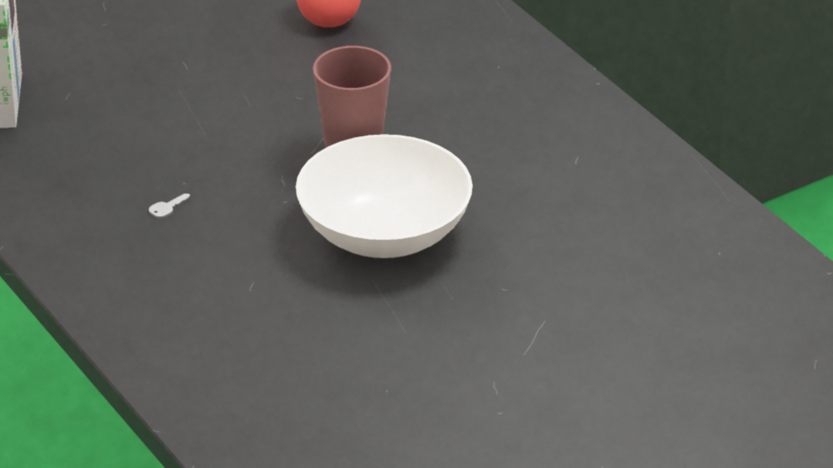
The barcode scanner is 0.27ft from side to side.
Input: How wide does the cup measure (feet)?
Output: Something like 0.2ft.
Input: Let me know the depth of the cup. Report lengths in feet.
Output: The camera is 10.1ft from the cup.
